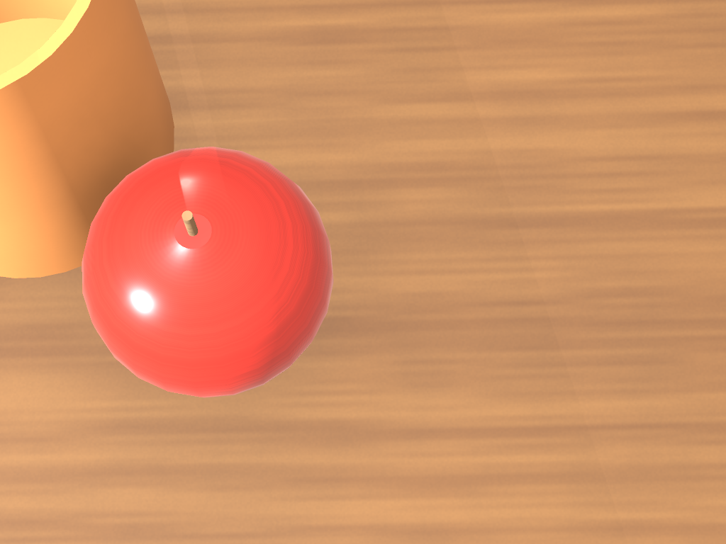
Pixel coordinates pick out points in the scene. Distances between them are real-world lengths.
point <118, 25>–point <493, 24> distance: 12.9 centimeters
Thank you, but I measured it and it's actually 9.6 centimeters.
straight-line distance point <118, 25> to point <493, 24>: 9.6 centimeters
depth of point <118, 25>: 35.7 centimeters
